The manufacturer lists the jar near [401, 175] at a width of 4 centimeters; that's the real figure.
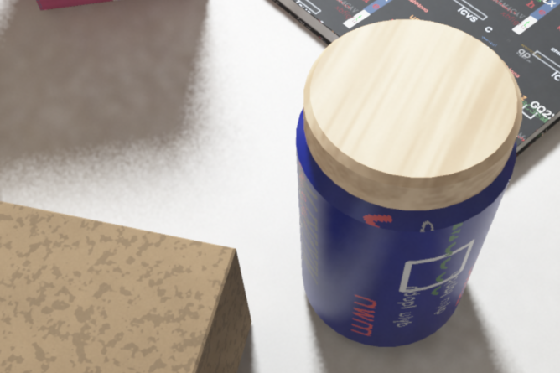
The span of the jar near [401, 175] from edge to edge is 4 centimeters.
